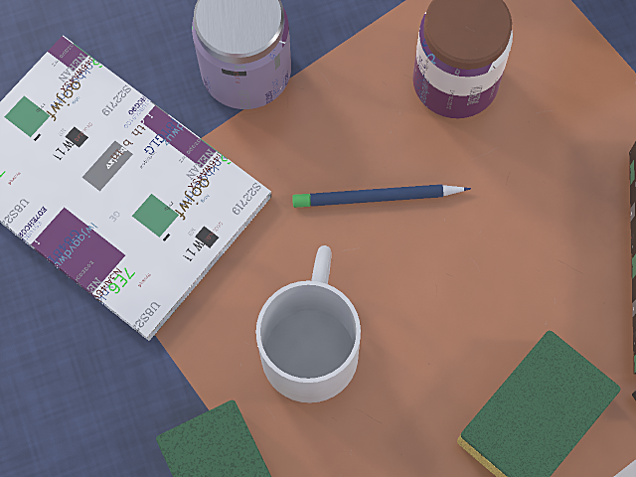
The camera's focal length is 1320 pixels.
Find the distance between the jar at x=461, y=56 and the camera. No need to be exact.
0.96 metres
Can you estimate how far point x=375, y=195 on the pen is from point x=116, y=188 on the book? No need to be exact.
0.2 metres
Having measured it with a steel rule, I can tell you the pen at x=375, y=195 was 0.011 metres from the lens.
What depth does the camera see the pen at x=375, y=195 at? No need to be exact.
I think there's been a mix-up: it looks like 1.03 metres, not 0.011 metres.
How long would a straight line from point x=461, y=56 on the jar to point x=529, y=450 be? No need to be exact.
0.29 metres
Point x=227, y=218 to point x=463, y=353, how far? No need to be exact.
0.21 metres
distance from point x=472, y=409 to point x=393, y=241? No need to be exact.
0.14 metres
